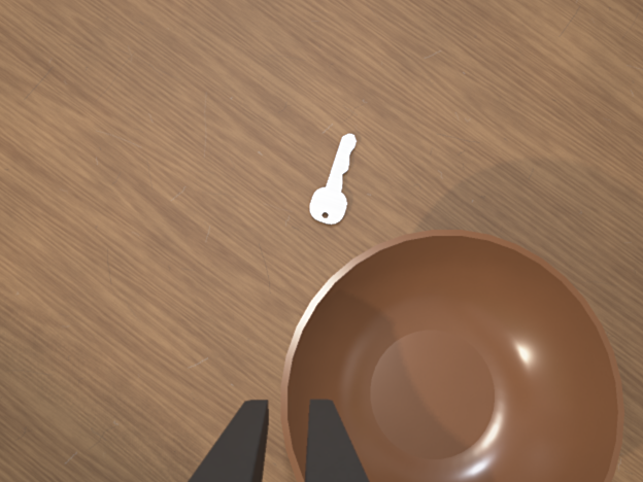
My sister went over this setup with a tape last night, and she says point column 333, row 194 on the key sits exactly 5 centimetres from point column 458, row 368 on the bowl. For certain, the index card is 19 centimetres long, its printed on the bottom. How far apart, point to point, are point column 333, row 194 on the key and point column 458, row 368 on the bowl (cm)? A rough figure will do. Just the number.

5

